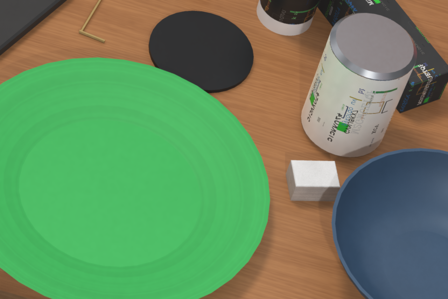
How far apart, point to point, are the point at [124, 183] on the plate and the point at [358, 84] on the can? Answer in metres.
0.21 m
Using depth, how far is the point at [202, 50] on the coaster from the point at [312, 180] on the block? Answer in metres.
0.17 m
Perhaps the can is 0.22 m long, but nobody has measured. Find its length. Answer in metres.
0.13 m
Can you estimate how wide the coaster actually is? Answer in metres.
0.09 m
